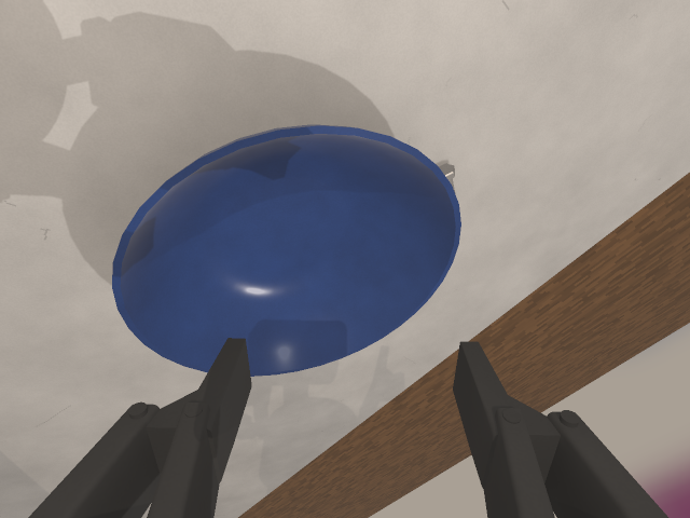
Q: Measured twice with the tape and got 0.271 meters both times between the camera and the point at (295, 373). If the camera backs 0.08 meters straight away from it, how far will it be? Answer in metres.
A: 0.351 meters
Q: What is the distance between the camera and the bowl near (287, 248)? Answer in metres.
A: around 0.184 meters
